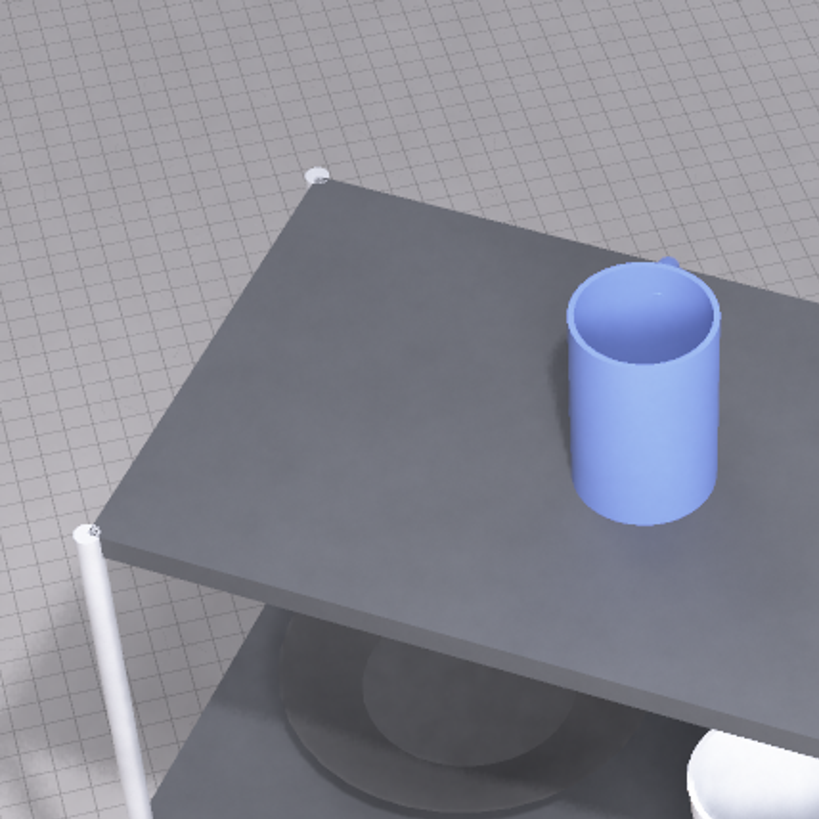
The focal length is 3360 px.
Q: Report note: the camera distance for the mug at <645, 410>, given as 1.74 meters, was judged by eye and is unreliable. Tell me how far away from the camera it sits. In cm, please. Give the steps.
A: Real size ~ 7.0 cm
Edges: (569, 391), (718, 391)
Size in pixels = 718 - 569 = 149 px
Distance = focal length * real size / size in pixels = 3360 * 7.0 / 149 = 157.9 cm
